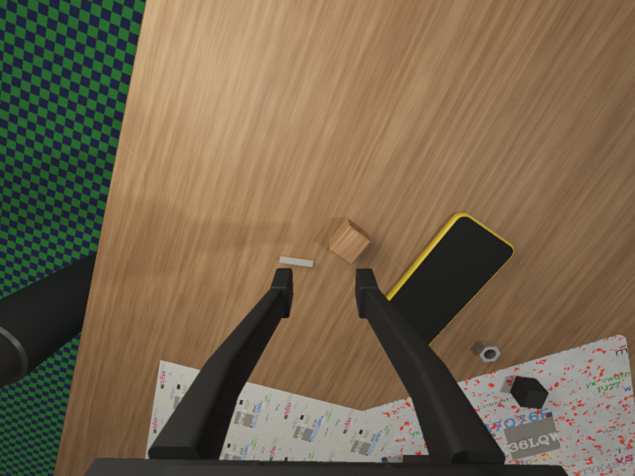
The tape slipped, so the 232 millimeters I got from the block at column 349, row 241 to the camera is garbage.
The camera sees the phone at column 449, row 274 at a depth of 290 millimeters.
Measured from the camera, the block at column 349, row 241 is 259 millimeters away.
